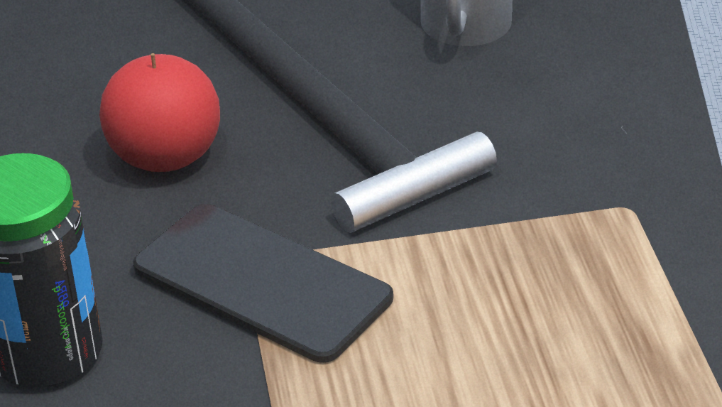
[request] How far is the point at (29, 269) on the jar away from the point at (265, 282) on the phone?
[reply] 16.5 cm
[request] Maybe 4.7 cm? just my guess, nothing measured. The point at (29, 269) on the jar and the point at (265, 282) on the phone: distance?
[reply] 16.5 cm
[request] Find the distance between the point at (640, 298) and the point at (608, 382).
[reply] 7.4 cm
